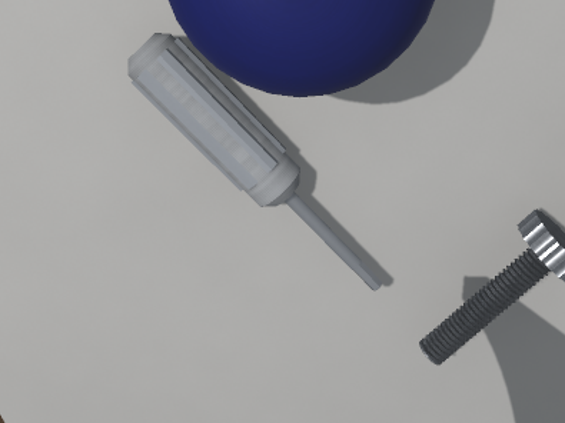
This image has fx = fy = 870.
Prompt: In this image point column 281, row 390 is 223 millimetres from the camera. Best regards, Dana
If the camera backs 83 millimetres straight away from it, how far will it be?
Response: 306 millimetres.

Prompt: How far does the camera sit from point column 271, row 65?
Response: 144 millimetres.

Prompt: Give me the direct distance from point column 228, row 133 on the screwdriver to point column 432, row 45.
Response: 47 millimetres.

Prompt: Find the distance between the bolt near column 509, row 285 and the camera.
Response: 193 millimetres.

